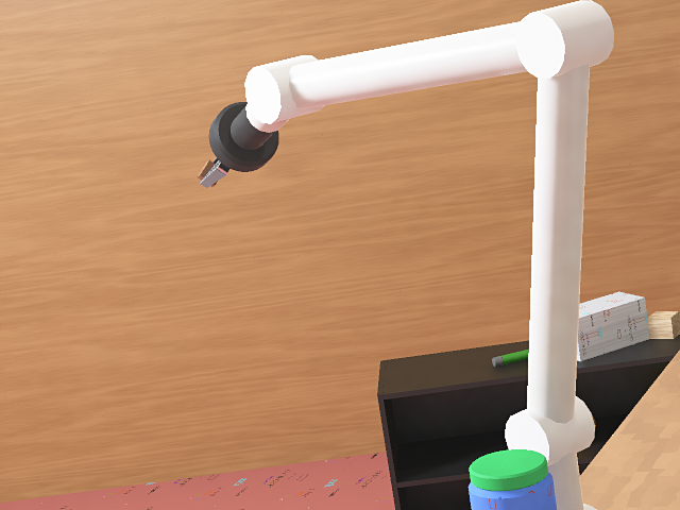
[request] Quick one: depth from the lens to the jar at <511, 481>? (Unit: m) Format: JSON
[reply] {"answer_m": 1.61}
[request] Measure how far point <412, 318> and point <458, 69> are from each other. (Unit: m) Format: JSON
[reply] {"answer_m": 3.06}
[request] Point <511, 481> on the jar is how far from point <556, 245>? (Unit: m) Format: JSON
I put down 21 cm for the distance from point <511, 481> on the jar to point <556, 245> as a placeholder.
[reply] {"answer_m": 0.23}
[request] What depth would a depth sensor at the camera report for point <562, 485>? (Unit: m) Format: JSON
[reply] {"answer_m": 1.75}
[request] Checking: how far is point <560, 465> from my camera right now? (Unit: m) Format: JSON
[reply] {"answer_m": 1.74}
